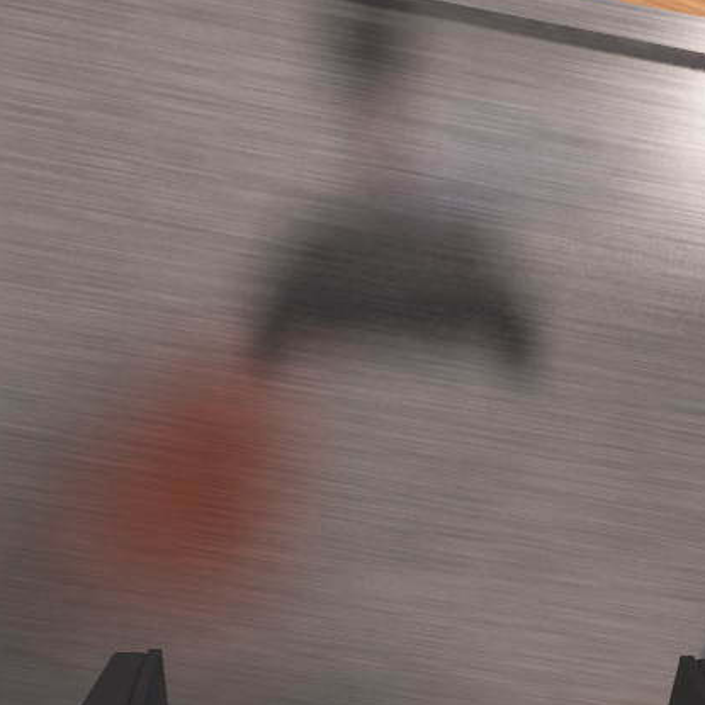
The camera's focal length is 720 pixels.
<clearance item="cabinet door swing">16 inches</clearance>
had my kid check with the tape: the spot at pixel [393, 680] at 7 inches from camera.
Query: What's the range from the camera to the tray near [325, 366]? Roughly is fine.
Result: About 6 inches.
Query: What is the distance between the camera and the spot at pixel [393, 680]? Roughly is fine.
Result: 7 inches.
